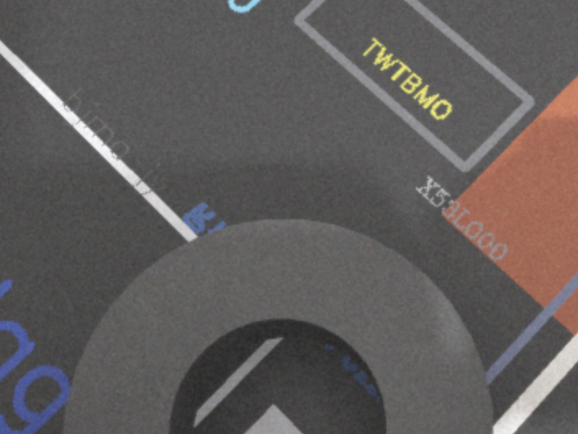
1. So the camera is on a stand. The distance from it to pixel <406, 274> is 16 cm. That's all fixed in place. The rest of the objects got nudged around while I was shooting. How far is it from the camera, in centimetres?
16 cm.
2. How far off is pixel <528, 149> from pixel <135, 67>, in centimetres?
8.2 cm
